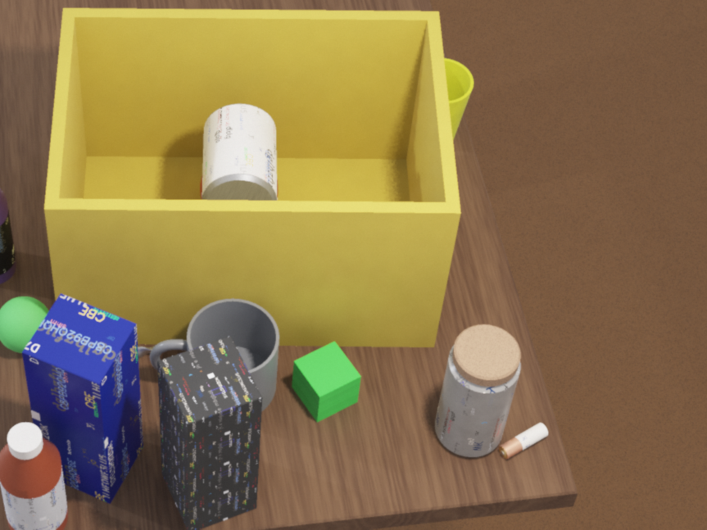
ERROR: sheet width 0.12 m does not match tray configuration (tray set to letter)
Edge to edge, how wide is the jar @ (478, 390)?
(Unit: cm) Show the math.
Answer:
Depth ≈ 150.9 cm
Edges: (443, 382), (512, 399)
Size in the image = √((512 - 443)² + (399 - 382)²) = 71 px
Focal length ≈ 1640 px
True size = depth × size in the image / focal length = 150.9 × 71 / 1640 = 6.5 cm
